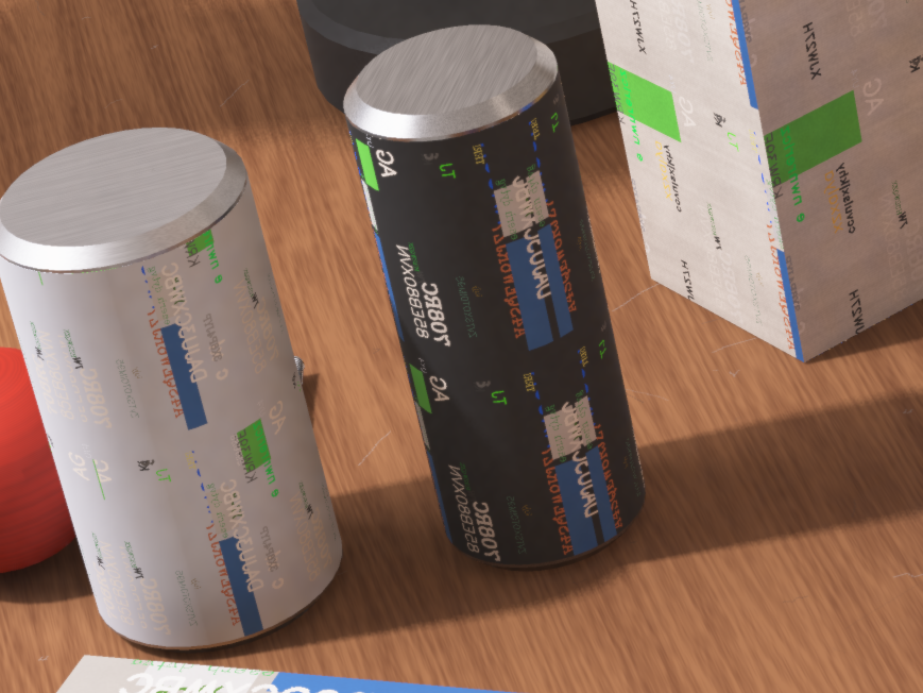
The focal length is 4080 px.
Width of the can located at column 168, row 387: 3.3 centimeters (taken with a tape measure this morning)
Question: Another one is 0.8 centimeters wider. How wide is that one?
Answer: 4.1 centimeters

